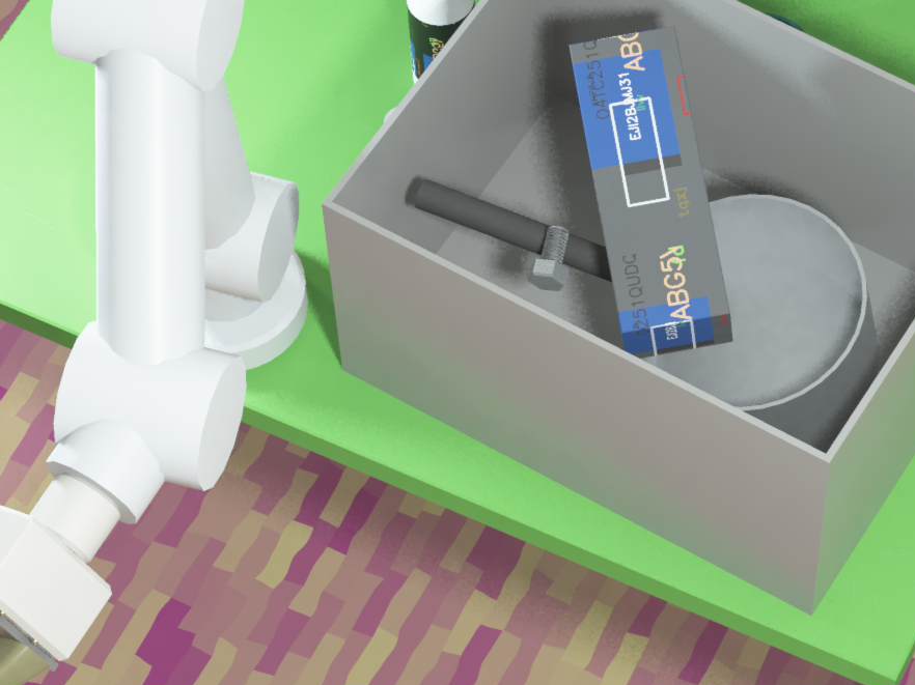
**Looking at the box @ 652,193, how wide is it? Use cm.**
About 7 centimetres

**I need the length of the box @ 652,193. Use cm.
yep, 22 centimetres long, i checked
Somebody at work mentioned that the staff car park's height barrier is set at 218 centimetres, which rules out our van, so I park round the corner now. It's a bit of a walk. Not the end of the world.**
22 centimetres

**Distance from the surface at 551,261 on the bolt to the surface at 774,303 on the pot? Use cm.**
About 18 centimetres

